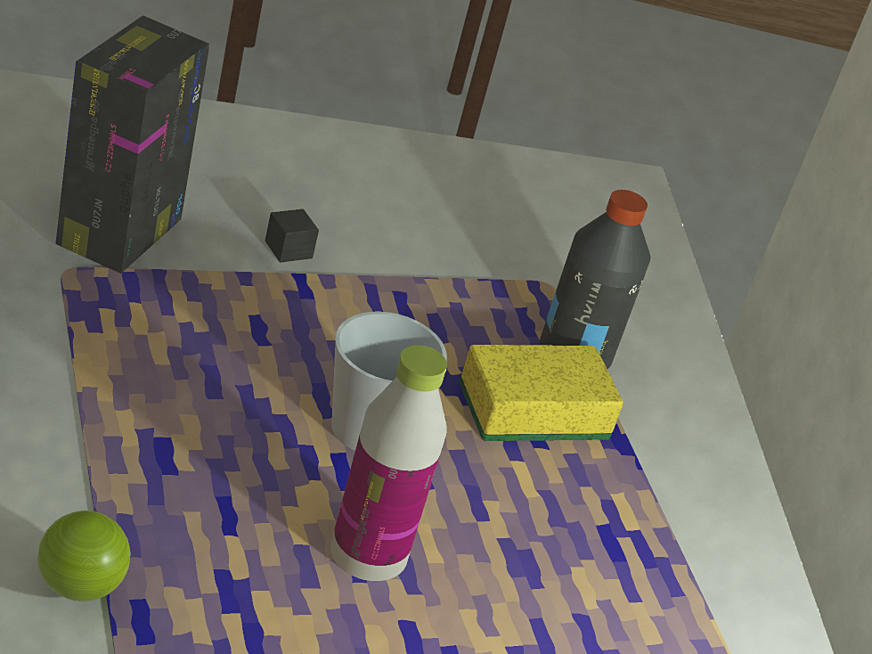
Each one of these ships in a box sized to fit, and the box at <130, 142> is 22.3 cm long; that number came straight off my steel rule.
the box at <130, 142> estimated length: 22.3 cm.
